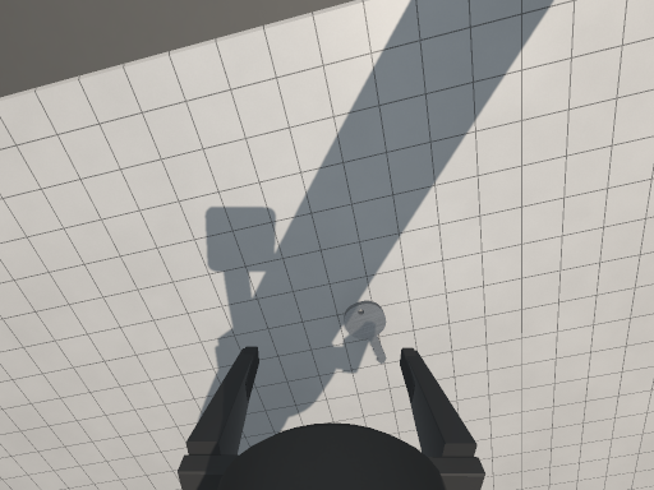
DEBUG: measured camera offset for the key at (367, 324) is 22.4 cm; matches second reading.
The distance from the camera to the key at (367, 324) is 22.4 cm.
